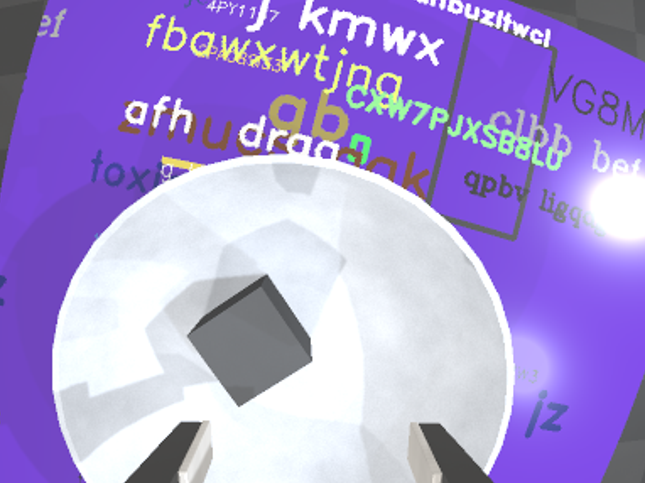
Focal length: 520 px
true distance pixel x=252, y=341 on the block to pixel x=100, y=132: 5 inches
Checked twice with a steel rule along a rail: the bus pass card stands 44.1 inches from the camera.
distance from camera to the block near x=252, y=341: 7.8 inches
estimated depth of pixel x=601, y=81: 9.4 inches
